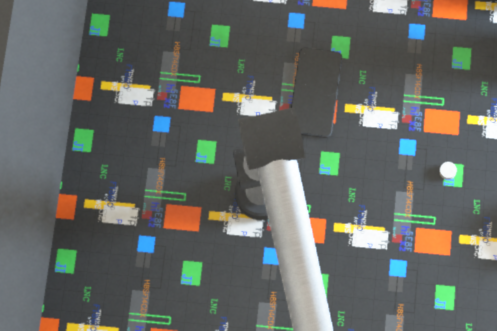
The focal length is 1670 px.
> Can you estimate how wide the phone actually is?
0.07 meters
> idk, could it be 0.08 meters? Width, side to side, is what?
0.07 meters
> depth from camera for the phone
2.73 meters
